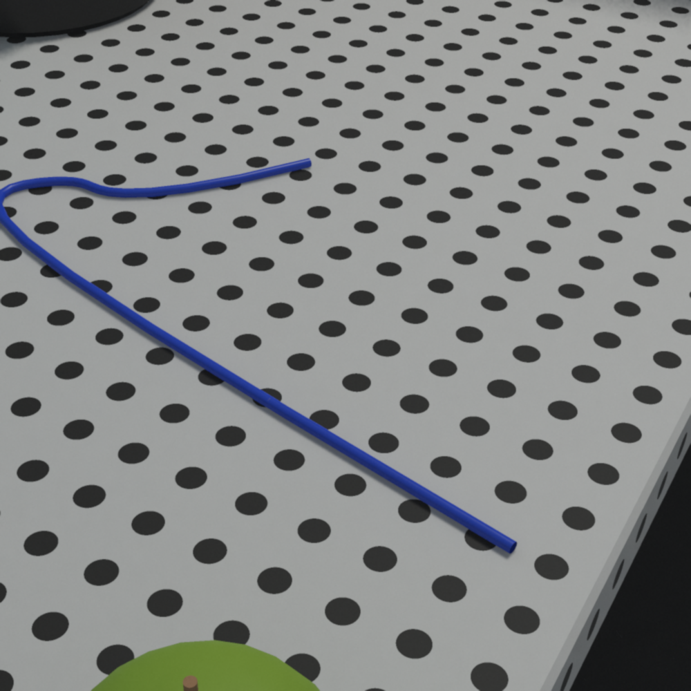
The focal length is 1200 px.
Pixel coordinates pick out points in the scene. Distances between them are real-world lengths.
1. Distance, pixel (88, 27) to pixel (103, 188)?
0.155 m.
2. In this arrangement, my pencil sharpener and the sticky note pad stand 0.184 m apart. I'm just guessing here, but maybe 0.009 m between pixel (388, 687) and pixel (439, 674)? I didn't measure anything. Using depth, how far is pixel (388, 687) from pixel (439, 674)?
0.013 m.
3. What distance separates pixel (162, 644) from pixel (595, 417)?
0.148 m.
